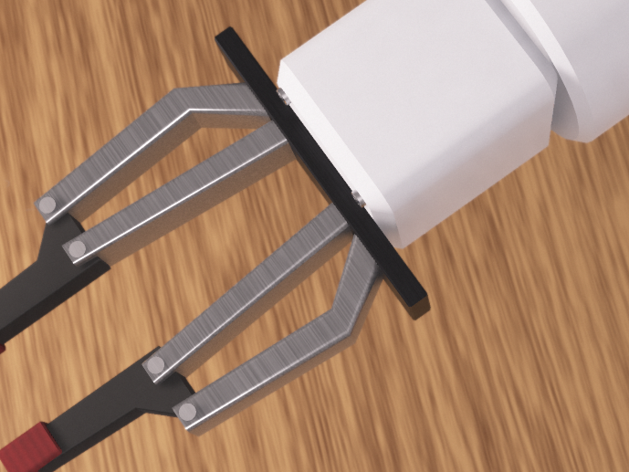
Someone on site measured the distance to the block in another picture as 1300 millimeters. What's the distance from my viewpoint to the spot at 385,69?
The camera sees the spot at 385,69 at a depth of 364 millimeters.
